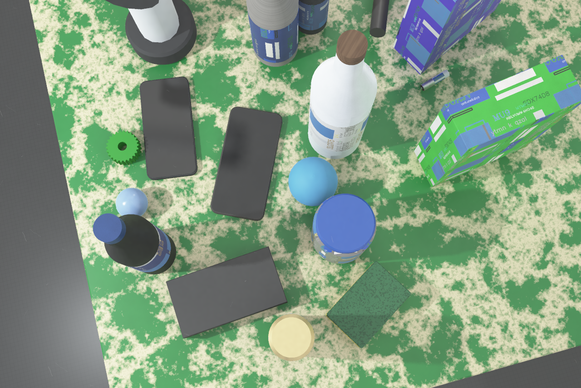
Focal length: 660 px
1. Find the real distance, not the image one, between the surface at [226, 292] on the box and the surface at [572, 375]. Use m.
1.234 m
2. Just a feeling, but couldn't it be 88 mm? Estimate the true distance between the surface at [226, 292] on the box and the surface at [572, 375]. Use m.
1.234 m
